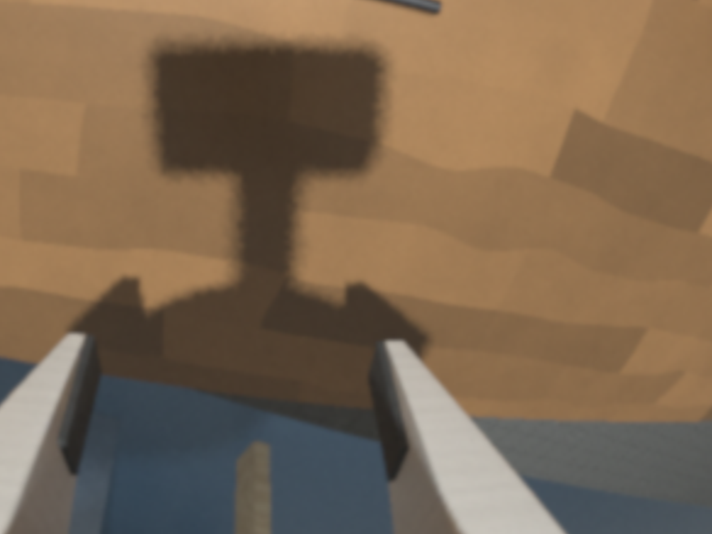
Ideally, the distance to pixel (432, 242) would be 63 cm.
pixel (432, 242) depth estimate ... 17.4 cm.
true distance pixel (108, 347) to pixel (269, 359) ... 5.9 cm.
